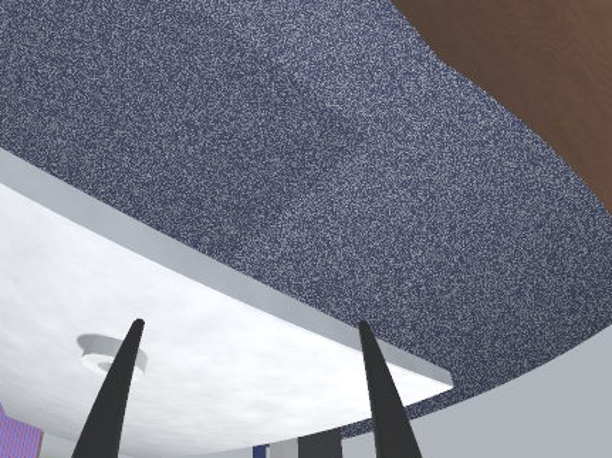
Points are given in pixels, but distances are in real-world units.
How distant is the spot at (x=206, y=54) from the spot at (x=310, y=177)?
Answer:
55 centimetres
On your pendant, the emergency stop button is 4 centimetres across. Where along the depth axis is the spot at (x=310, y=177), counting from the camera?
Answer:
115 centimetres
